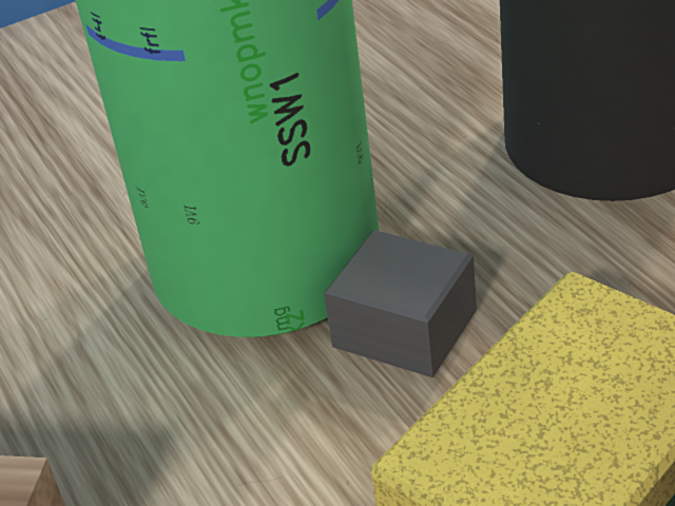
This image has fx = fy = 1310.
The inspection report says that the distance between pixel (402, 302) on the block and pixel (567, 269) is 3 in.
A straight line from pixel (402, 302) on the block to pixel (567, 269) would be 3 in long.
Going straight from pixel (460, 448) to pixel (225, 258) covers 4 in.
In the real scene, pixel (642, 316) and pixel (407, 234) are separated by 4 in, point to point.
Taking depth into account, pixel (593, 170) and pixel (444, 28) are 6 in apart.
